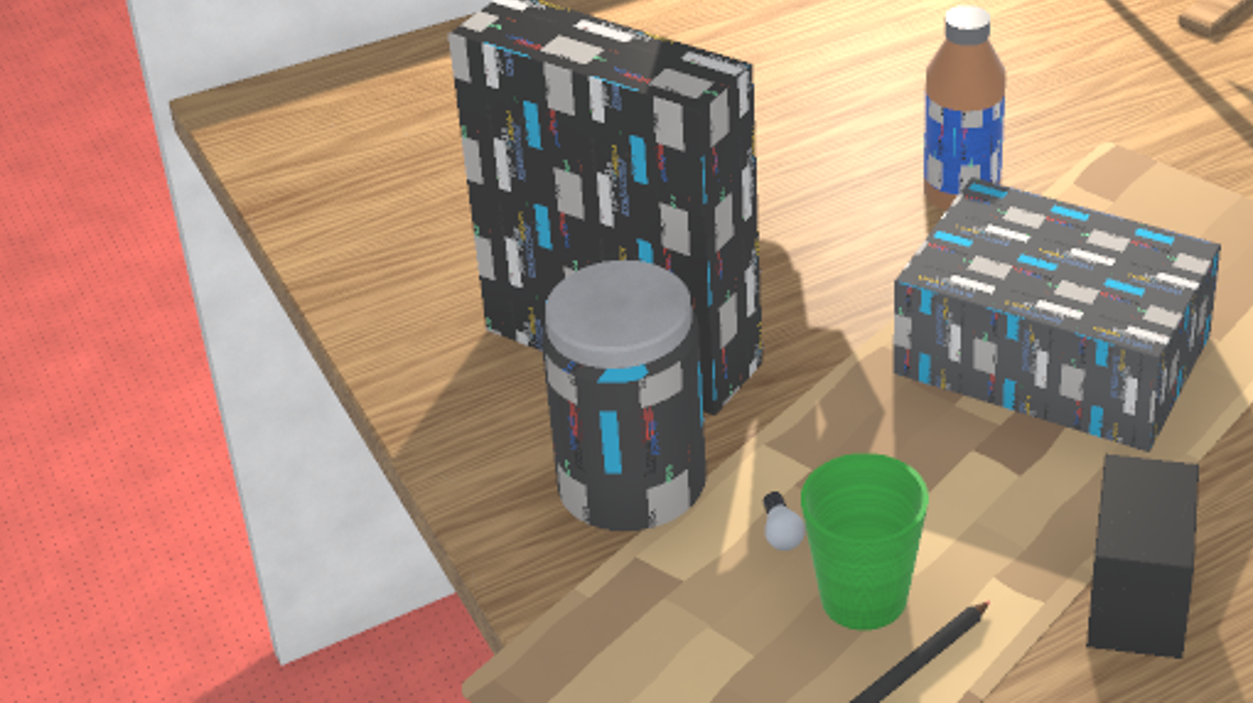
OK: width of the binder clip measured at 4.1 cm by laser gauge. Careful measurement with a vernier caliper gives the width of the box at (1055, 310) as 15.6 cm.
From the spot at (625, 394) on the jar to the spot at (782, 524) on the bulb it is 10.1 cm.
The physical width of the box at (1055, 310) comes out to 15.6 cm.
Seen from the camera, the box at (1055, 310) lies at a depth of 102.6 cm.
